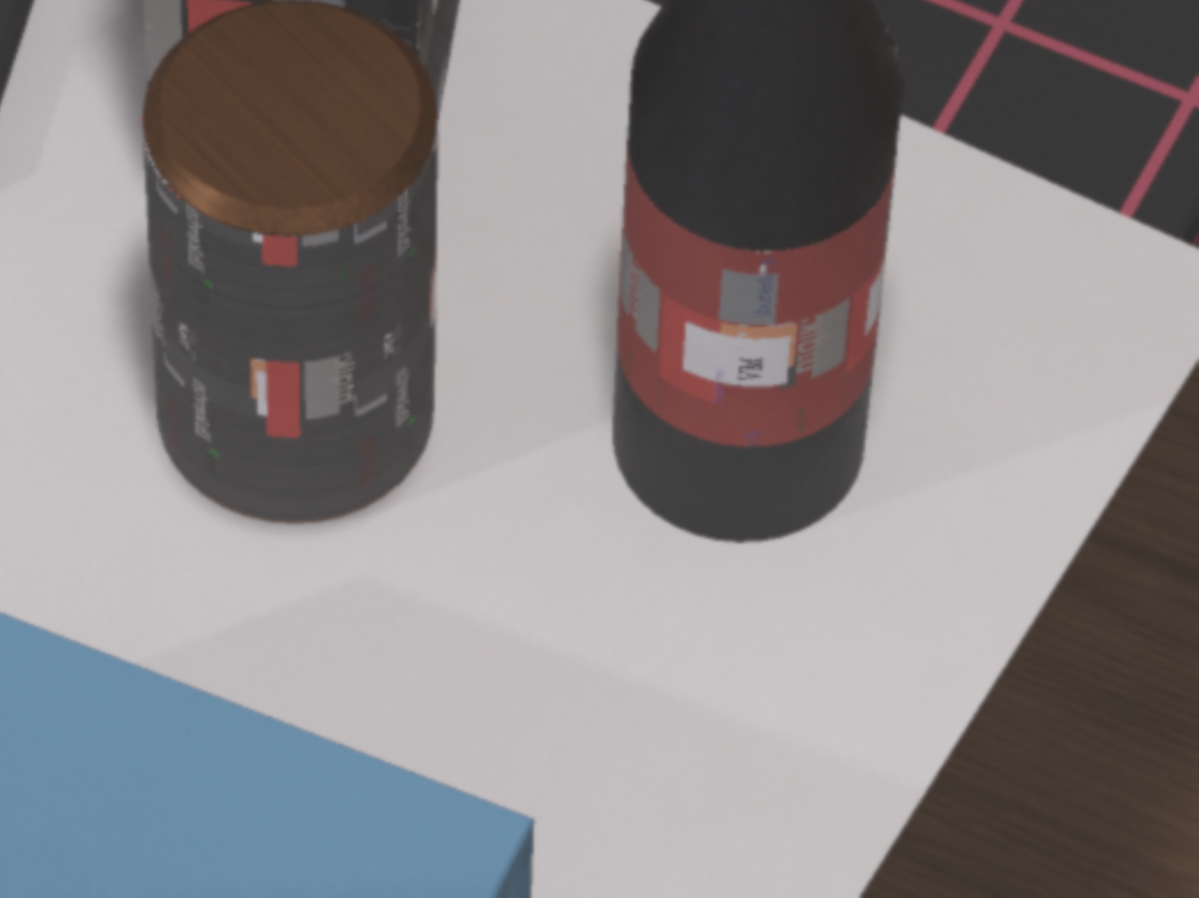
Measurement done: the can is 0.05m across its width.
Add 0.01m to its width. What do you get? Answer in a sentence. That comes to 0.06m.
